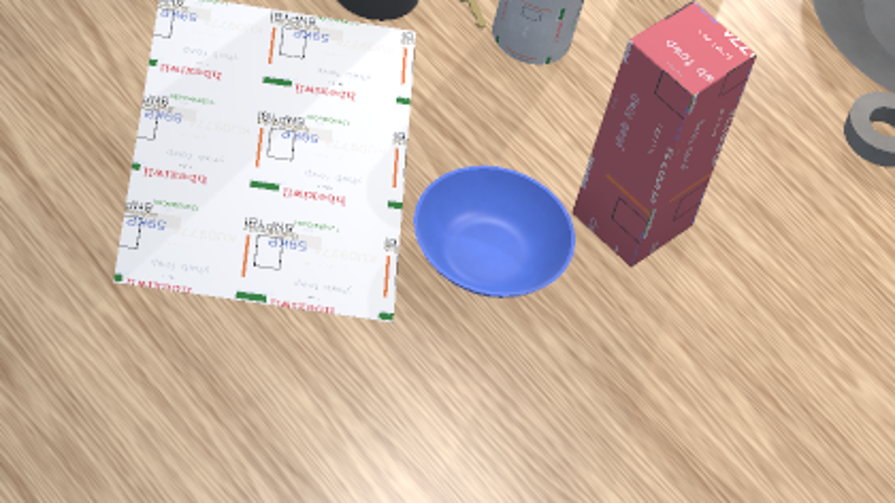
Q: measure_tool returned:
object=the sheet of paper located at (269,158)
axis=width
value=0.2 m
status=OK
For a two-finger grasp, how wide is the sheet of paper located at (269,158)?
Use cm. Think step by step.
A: Actual size = 20.0 cm (given)
No estimate is needed, so the answer is 20.0 cm.
